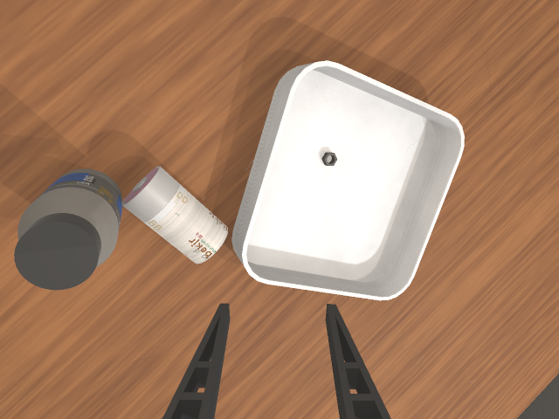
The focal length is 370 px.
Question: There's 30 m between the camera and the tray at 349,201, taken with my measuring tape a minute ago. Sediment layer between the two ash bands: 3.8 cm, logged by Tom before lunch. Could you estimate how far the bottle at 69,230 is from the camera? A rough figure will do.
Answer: 15 cm

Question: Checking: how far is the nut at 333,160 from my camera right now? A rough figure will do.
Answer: 28 cm

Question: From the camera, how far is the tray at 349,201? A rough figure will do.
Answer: 30 m can't be right. It looks like about 30 cm.

